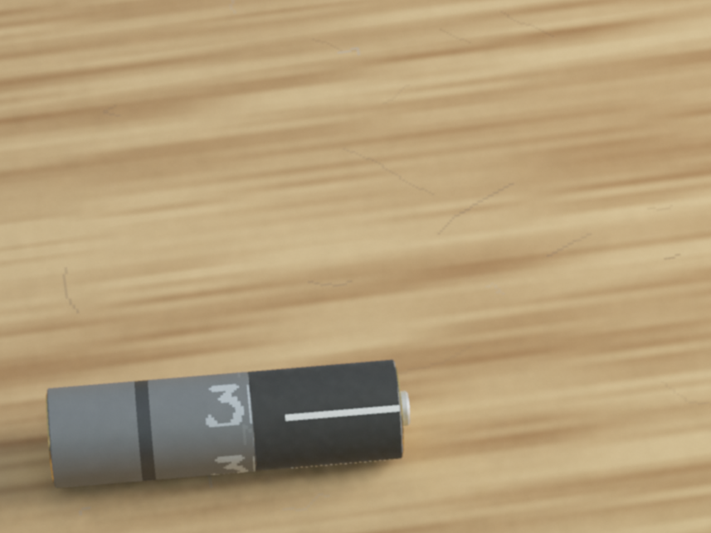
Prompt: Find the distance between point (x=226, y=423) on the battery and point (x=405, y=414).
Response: 0.026 meters

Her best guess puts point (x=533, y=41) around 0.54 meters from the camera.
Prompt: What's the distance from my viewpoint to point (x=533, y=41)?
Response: 0.576 meters

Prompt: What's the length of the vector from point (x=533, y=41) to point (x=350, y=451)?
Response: 0.092 meters

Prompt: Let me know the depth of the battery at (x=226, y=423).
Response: 0.512 meters

